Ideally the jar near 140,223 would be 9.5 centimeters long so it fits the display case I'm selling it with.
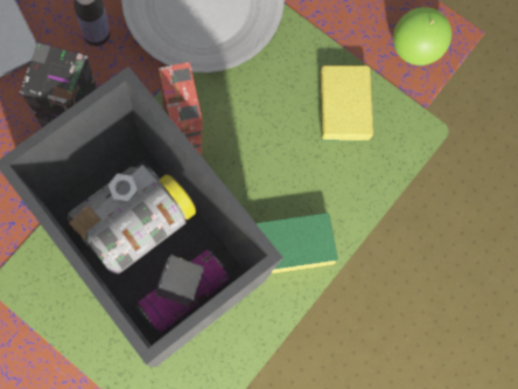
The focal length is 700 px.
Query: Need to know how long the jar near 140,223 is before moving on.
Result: 12.9 centimeters.
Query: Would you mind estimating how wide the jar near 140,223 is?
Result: 6.2 centimeters.
